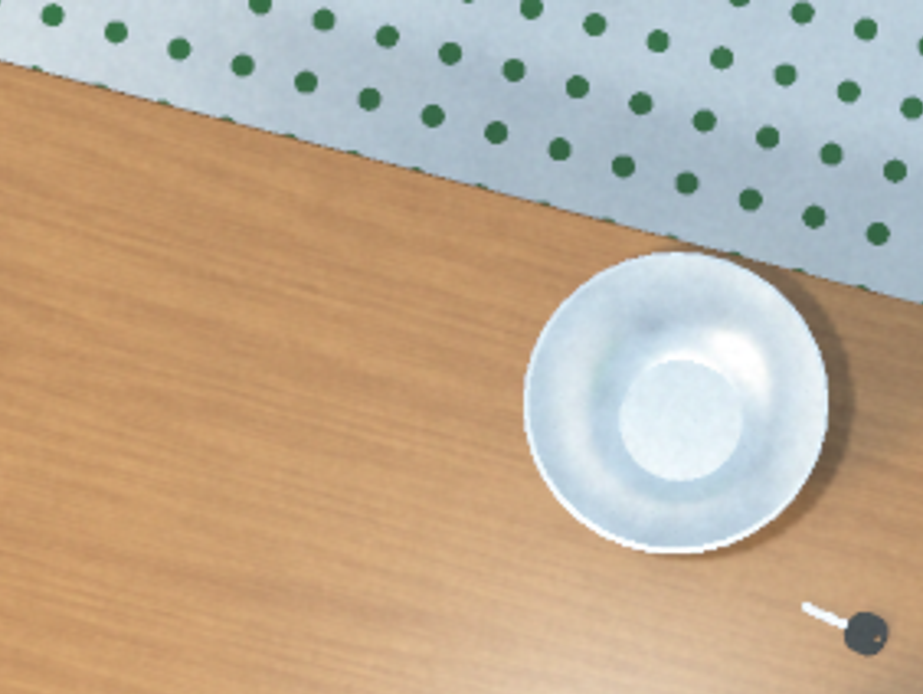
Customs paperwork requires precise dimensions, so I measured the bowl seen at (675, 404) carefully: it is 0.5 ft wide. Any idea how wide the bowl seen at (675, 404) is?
0.5 ft
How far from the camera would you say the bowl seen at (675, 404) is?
10.5 ft
